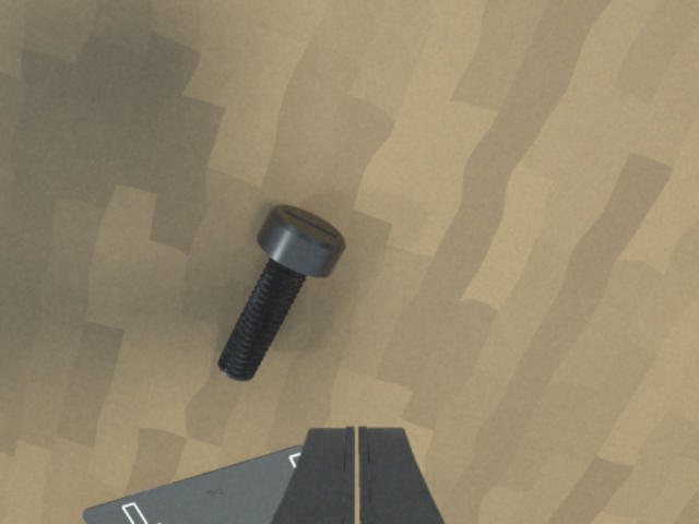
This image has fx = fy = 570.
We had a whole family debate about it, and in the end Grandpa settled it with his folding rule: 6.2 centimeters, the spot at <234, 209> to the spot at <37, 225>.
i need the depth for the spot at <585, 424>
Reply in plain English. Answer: Depth: 20.2 centimeters.
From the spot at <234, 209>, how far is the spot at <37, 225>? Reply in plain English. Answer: It comes to 6.2 centimeters.
